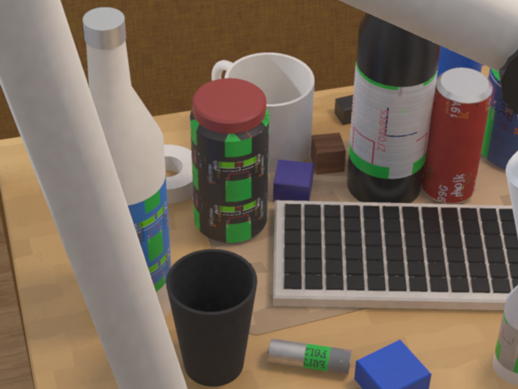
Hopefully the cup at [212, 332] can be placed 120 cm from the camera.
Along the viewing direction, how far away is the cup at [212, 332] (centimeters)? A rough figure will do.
93
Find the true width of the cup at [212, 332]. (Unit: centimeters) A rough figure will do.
6
